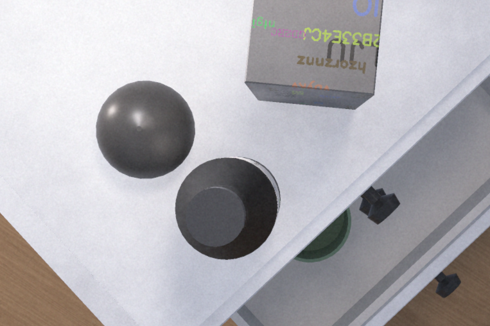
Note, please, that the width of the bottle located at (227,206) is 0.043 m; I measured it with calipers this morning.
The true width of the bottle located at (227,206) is 0.043 m.
